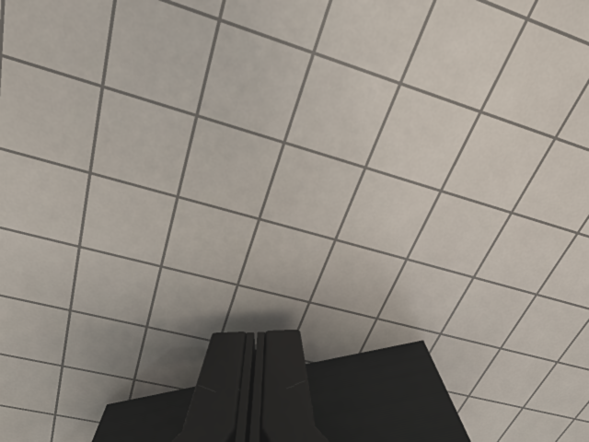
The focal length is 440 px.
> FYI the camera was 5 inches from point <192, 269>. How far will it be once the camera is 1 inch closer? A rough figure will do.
4 inches.
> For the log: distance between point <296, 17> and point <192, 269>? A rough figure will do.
3 inches.
